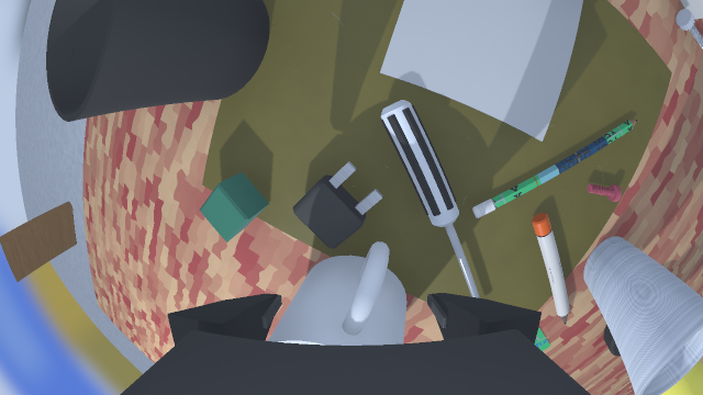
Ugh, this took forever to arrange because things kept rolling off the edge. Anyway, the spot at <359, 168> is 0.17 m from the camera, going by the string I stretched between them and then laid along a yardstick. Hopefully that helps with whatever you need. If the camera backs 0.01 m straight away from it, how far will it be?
0.18 m.
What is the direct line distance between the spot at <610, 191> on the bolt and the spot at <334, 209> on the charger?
0.187 m.
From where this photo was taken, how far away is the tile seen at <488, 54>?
0.127 m.
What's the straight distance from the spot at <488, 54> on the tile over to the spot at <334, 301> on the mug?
0.165 m.
